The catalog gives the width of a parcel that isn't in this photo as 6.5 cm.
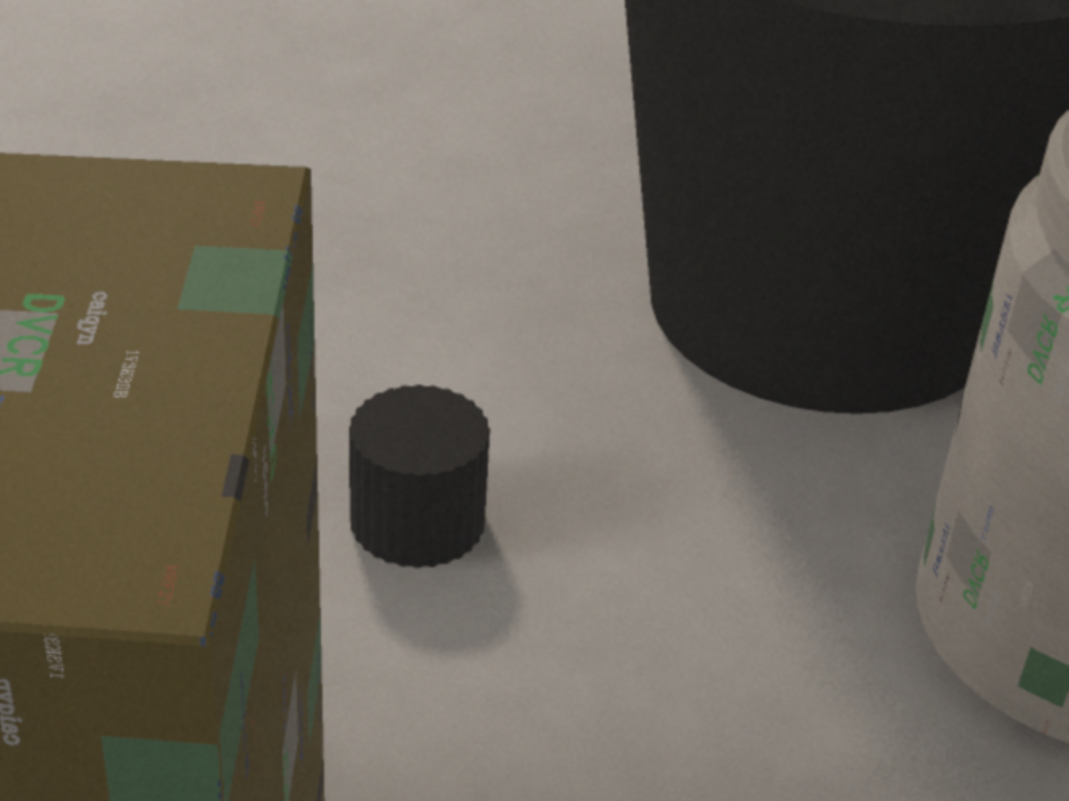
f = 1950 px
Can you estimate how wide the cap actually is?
3.3 cm.
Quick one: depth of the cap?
45.4 cm.
